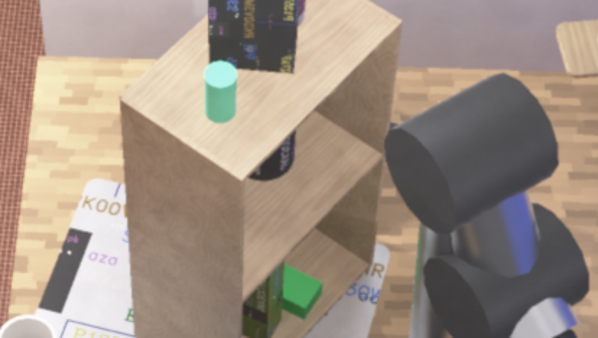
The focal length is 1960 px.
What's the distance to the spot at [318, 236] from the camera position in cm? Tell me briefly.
Somewhere near 237 cm.
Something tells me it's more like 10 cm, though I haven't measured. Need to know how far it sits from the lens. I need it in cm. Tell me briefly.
It's roughly 237 cm from the lens.
